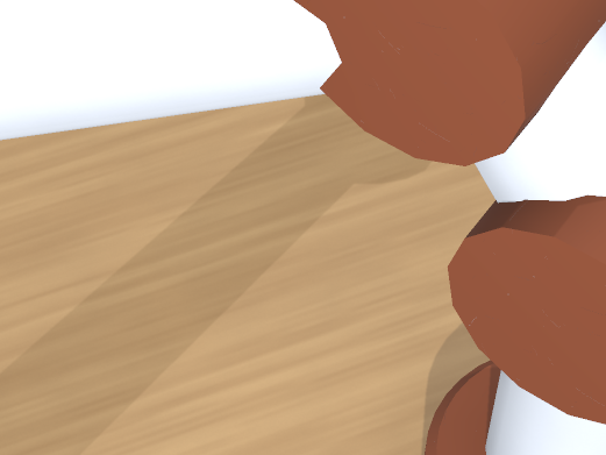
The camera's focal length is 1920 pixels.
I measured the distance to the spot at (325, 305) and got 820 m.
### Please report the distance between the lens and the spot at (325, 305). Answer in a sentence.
I think there's been a mix-up: it looks like 820mm, not 820 m.

